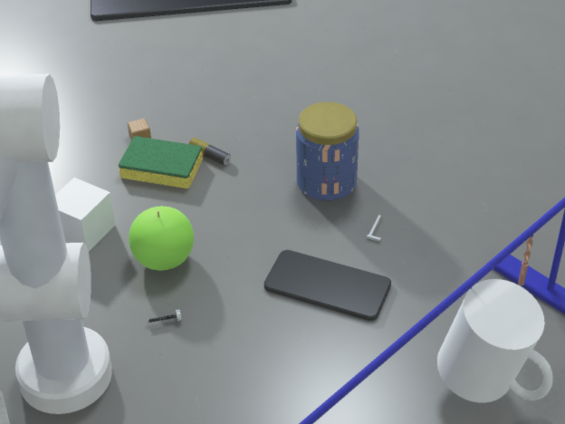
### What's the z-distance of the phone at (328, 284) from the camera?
51.3 inches

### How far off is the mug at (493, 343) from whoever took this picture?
41.5 inches

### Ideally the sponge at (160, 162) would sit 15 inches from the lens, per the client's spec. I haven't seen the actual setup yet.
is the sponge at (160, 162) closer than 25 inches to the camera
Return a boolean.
false

